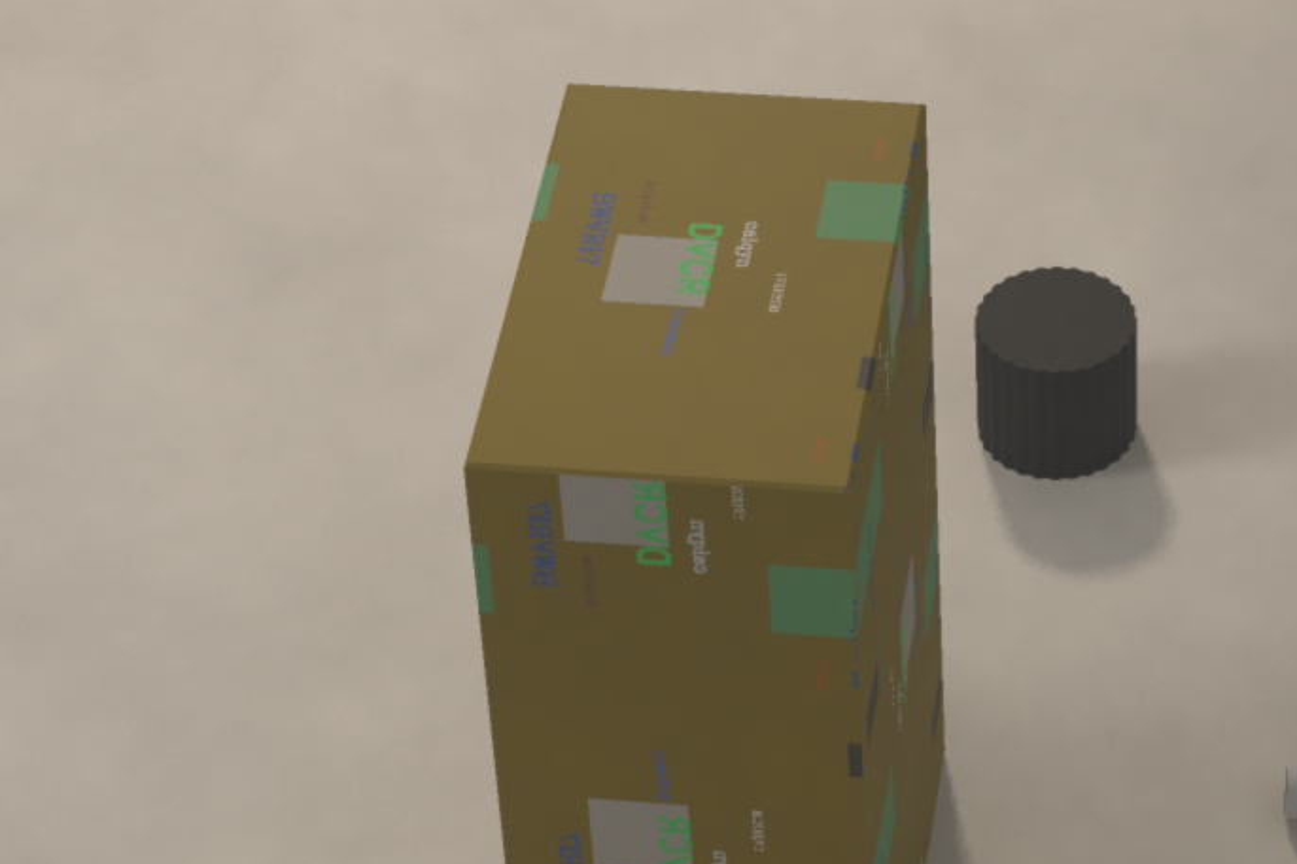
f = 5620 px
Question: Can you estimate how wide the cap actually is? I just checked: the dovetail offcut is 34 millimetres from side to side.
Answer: About 33 millimetres across.

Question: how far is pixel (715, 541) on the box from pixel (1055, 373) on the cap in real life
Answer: Estimated: 225 millimetres.

